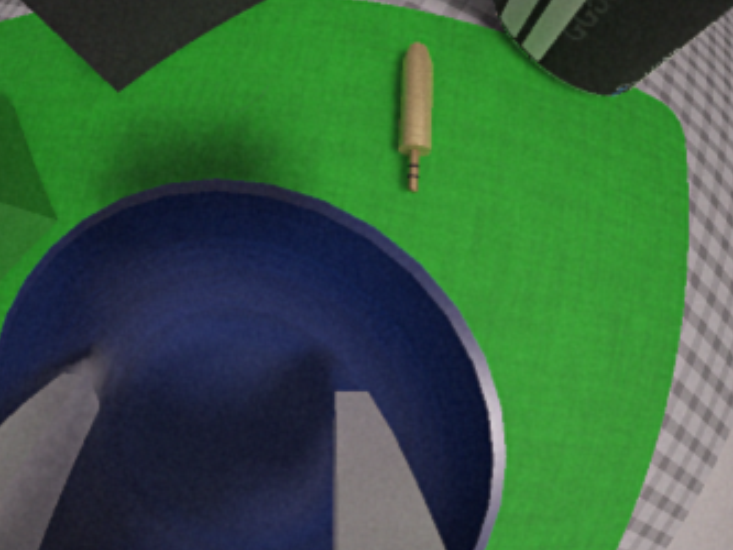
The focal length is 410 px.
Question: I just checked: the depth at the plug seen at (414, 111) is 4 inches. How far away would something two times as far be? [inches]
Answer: 8 inches.

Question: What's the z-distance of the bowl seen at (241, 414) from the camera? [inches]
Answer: ~3.8 inches.

